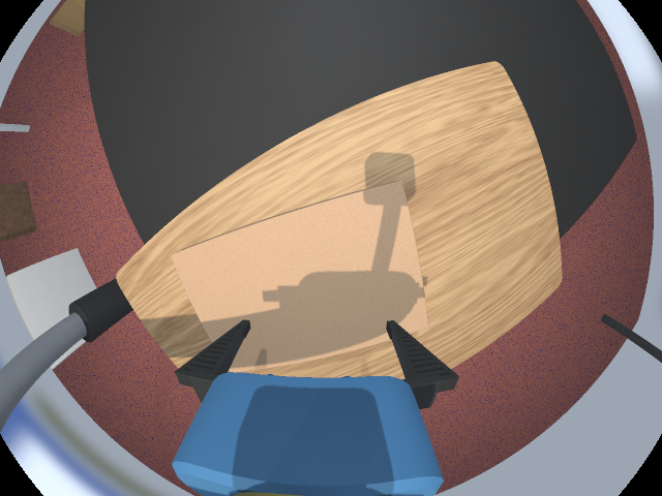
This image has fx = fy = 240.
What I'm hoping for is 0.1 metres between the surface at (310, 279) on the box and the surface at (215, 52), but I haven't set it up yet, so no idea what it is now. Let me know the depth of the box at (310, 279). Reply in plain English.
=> Depth: 0.228 metres.
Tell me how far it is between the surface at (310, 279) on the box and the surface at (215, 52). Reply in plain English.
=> About 0.299 metres apart.
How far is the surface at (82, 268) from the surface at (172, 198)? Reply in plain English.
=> My estimate is 1.613 metres.
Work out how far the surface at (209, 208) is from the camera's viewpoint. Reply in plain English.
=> 0.241 metres or so.
